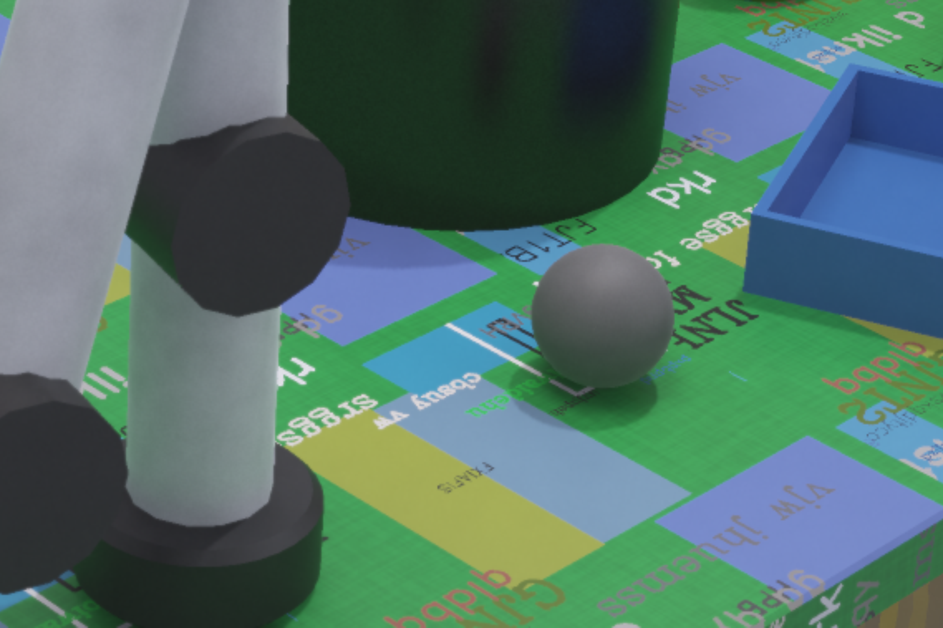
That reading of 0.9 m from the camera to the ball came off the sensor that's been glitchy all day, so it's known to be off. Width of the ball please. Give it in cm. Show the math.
Distance ≈ 127.8 cm
Edge pixels: (531, 315), (673, 315)
Span in the image = 673 − 531 = 142 px
Focal length ≈ 3410 px
Physical span = distance × span in the image / focal length = 127.8 × 142 / 3410 = 5.3 cm
